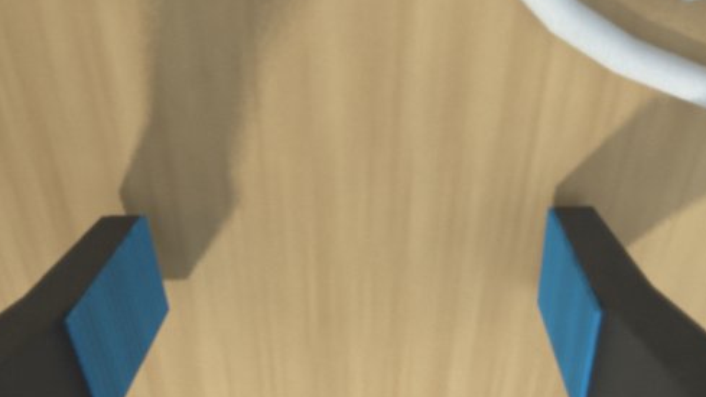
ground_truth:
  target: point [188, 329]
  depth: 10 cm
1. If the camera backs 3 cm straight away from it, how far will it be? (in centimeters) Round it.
13 cm
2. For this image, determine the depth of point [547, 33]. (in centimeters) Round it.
7 cm
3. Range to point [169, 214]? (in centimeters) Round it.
9 cm
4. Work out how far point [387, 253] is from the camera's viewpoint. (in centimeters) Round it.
9 cm
